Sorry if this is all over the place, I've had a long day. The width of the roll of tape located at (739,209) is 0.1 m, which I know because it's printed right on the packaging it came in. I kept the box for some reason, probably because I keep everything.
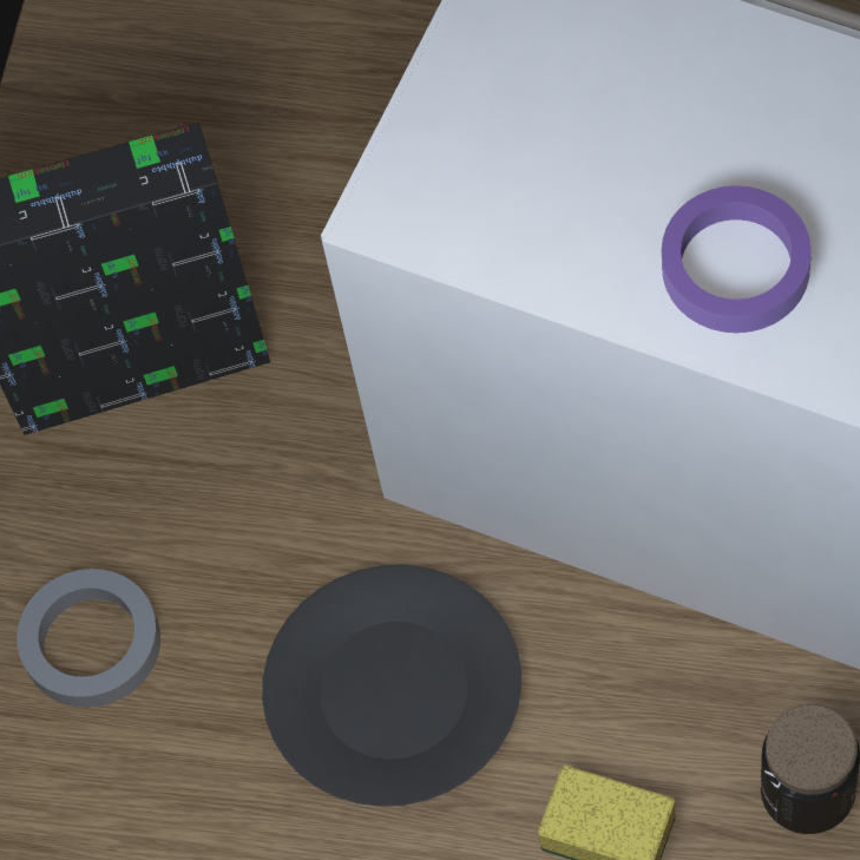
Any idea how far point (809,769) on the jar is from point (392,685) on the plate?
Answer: 0.4 m.
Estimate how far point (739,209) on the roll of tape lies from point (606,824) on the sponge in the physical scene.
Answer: 0.5 m.
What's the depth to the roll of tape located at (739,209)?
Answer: 2.1 m.
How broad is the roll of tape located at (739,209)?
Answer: 0.1 m.
